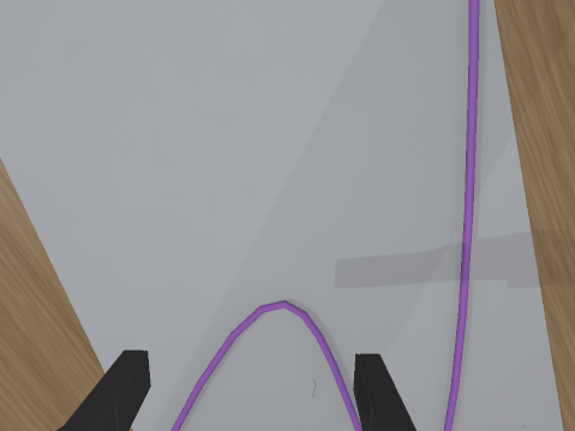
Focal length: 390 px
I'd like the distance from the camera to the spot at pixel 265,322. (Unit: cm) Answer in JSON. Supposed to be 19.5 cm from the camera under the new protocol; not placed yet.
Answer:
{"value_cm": 17.8}
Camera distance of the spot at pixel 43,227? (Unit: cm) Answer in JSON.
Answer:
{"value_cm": 16.5}
